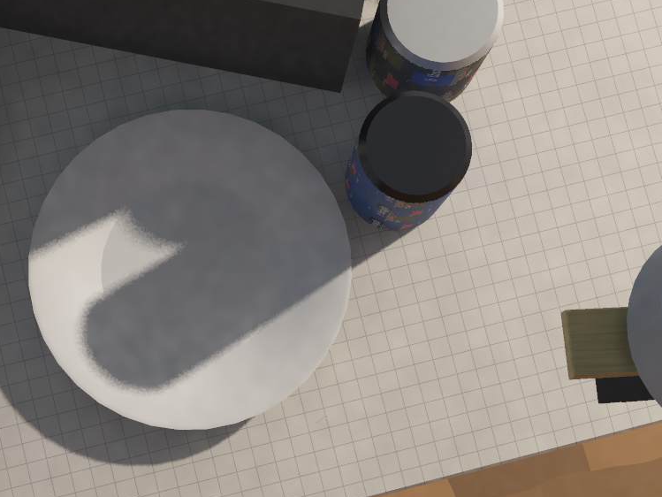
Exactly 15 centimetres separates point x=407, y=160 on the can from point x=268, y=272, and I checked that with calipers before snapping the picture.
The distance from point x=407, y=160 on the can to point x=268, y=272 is 15 centimetres.
